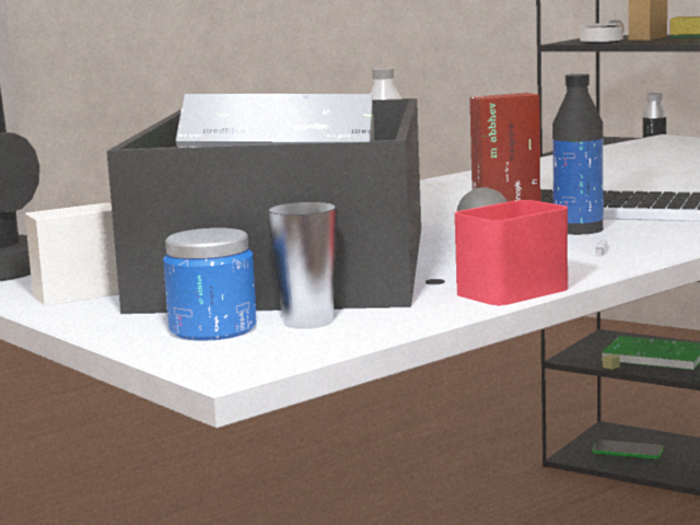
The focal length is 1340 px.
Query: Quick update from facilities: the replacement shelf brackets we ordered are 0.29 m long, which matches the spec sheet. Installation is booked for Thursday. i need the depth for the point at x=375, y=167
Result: Roughly 1.33 m
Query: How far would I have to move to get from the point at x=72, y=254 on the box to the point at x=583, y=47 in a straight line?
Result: Roughly 1.49 m
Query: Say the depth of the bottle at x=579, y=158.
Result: Roughly 1.64 m
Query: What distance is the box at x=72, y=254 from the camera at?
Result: Roughly 1.43 m
